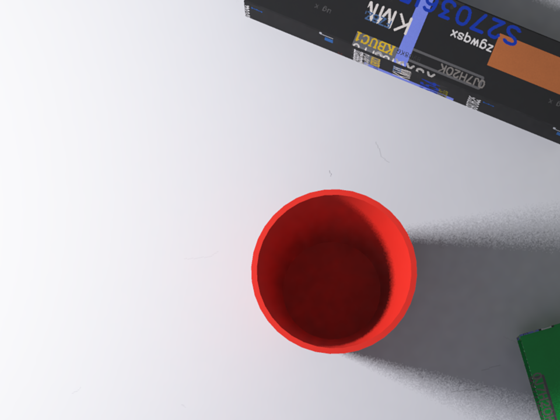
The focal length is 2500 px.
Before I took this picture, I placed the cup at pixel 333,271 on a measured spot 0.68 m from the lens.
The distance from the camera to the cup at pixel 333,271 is 0.68 m.
